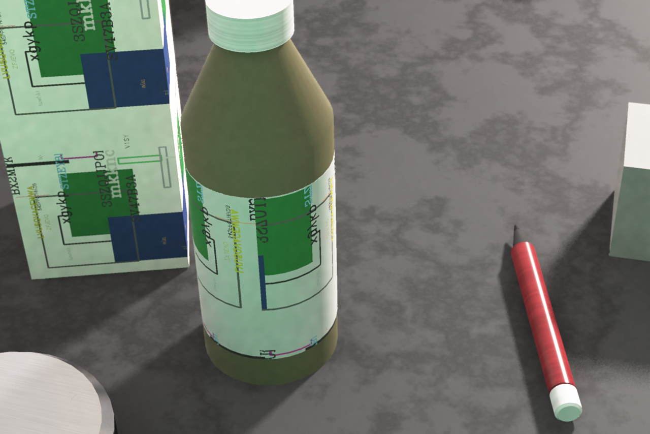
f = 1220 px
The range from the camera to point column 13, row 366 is 460 millimetres.
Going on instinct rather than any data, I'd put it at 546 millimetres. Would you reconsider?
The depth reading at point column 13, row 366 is 460 millimetres.
